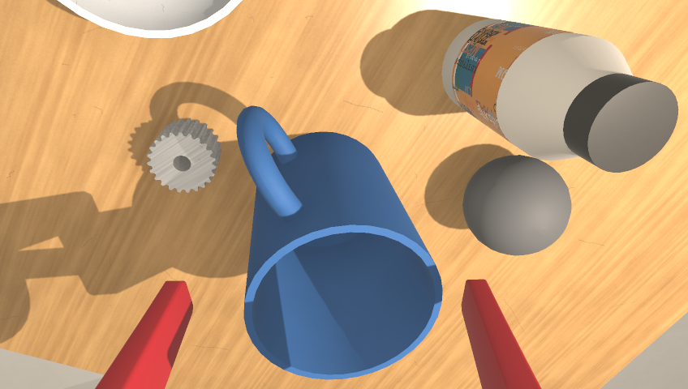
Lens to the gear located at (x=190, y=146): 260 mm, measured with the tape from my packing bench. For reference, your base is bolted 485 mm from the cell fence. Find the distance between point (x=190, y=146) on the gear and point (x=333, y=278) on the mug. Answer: Straight line: 134 mm.
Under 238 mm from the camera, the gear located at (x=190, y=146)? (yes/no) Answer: no
